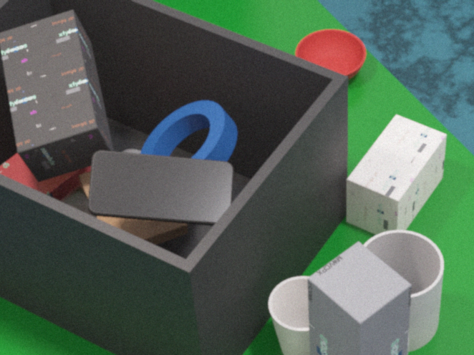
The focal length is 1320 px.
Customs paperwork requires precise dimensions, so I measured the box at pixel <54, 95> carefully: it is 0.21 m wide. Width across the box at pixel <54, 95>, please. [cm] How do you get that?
Actual size = 21.0 cm (your figure)
Answer: 21.0 cm
